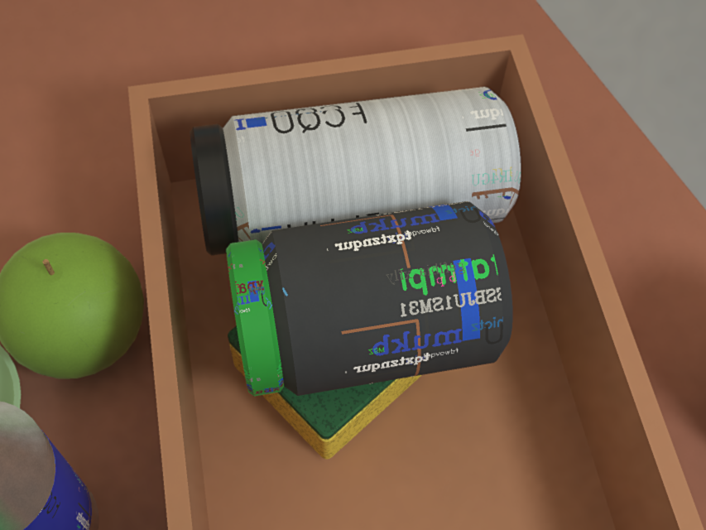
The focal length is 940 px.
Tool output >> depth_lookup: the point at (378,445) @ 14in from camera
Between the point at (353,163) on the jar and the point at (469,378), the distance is 4in.
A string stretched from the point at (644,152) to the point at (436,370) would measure 6.9in.
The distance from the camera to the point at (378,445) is 14in.
